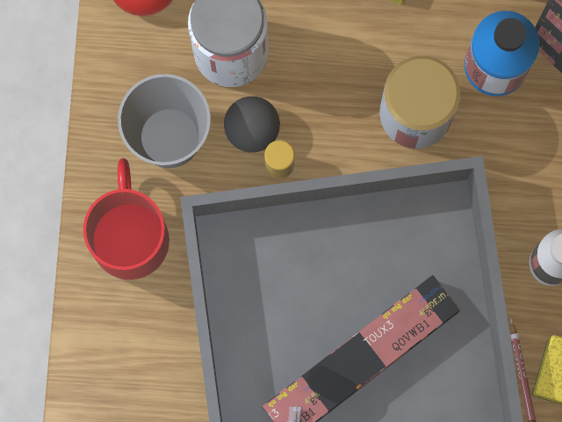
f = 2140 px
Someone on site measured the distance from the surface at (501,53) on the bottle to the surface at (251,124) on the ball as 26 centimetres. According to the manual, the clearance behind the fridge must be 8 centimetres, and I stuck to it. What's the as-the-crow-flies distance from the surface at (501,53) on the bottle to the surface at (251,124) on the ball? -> 26 centimetres
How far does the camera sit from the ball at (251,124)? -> Depth: 214 centimetres.
